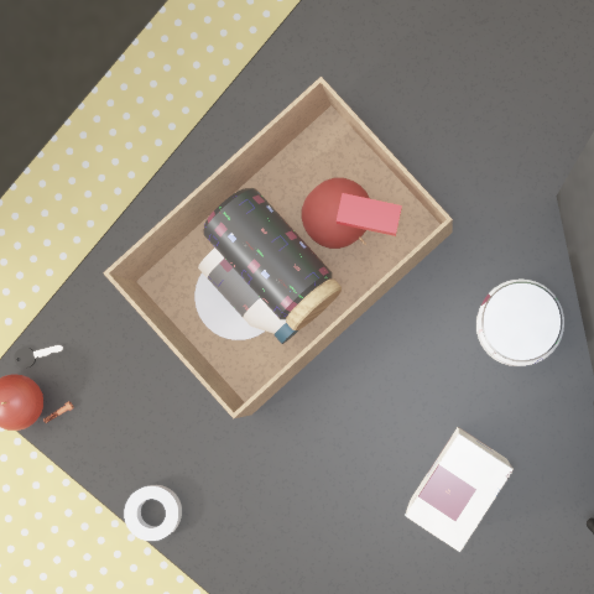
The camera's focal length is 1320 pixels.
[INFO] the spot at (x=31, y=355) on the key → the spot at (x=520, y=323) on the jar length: 0.55 m
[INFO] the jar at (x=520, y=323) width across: 0.09 m
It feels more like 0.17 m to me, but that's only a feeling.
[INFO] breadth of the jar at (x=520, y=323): 0.09 m
